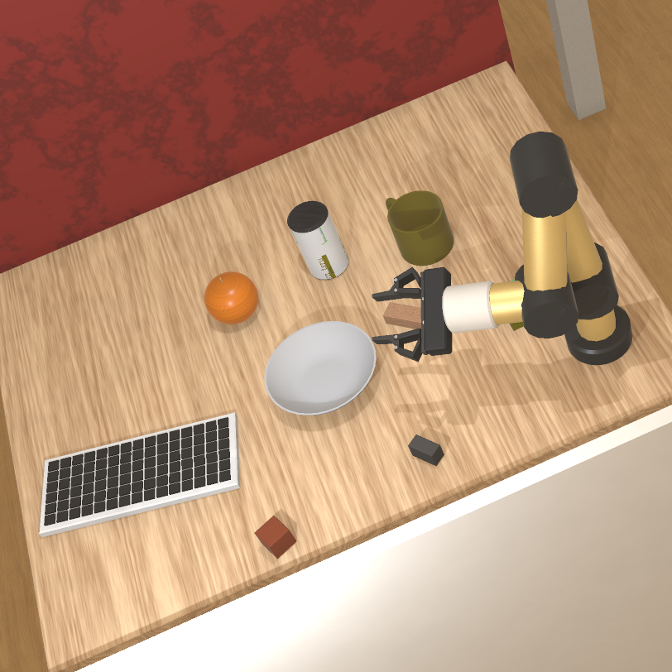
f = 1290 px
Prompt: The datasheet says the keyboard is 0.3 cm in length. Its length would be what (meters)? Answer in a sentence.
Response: I think there's been a mix-up: it looks like 0.3 metres, not 0.3 cm.

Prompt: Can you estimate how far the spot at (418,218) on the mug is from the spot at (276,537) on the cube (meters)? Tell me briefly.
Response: Straight line: 0.6 metres.

